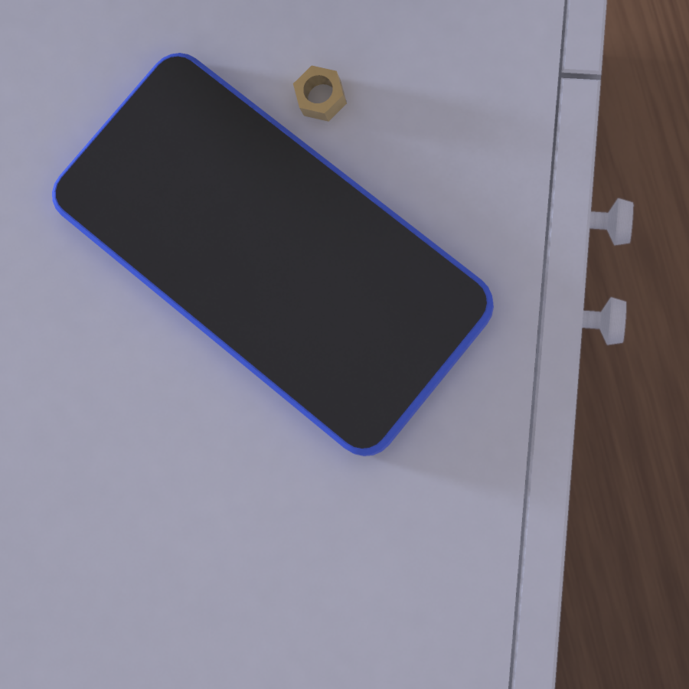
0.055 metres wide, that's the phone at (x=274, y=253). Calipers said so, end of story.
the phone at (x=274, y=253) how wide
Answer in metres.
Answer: 0.055
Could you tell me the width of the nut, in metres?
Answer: 0.012
